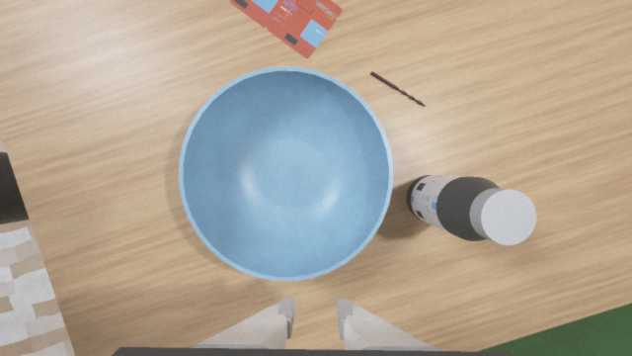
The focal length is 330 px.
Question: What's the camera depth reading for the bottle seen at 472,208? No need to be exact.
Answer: 0.19 m

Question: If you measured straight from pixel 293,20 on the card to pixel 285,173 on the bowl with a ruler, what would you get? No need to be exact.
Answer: 0.14 m

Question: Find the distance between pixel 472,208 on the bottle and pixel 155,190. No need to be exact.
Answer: 0.26 m

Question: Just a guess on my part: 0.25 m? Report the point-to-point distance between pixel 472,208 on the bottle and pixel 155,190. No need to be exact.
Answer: 0.26 m

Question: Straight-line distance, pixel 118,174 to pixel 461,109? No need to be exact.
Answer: 0.31 m

